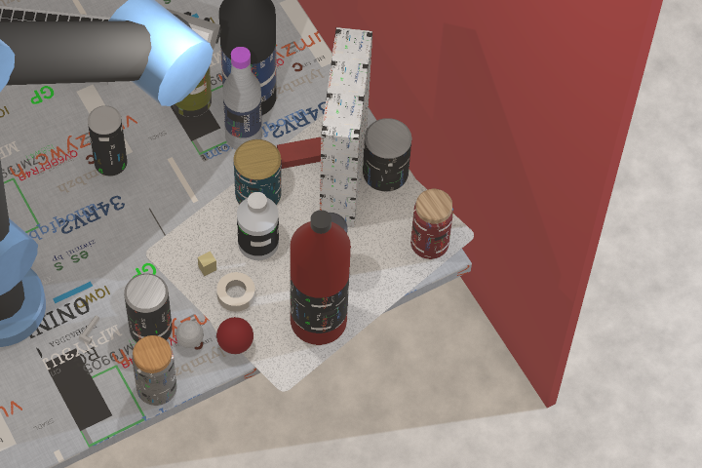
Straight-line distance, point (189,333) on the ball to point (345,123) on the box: 0.4m.
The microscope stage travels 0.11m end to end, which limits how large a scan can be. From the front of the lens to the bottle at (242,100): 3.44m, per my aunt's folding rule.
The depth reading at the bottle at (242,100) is 3.44m.
